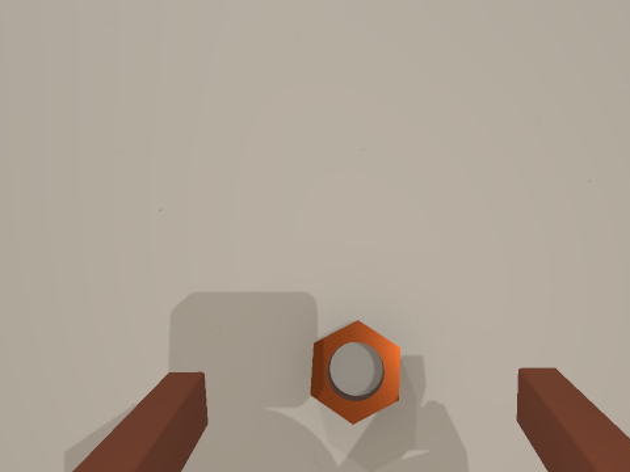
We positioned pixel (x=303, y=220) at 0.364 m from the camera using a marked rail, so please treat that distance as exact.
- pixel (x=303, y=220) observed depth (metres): 0.364
